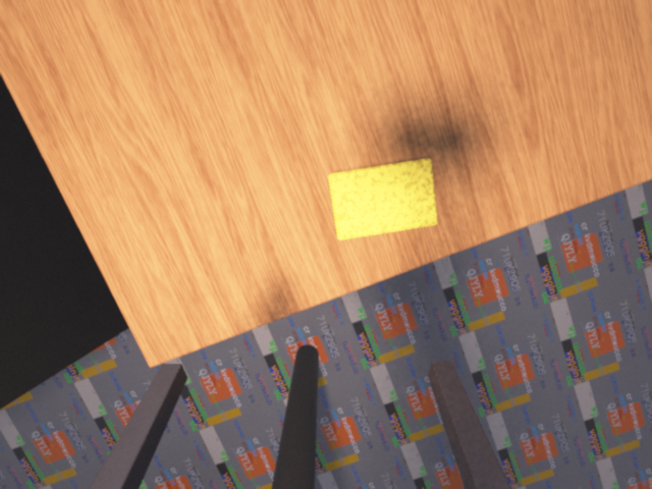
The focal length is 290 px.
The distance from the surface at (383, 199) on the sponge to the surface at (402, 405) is 1181mm.
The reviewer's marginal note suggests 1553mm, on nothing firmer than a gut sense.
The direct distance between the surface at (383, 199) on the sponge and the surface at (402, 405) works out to 1181mm.
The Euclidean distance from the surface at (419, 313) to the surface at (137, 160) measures 1058mm.
